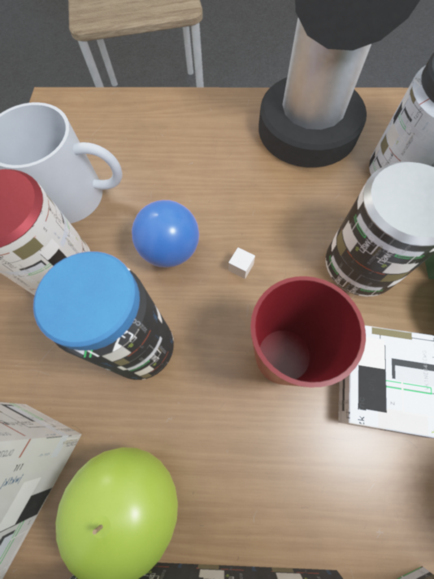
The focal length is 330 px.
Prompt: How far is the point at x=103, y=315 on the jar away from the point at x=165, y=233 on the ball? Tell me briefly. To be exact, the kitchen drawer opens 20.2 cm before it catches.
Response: About 12.9 cm, straight-line.

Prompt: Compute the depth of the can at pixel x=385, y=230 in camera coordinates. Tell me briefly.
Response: Estimated at 23.4 cm.

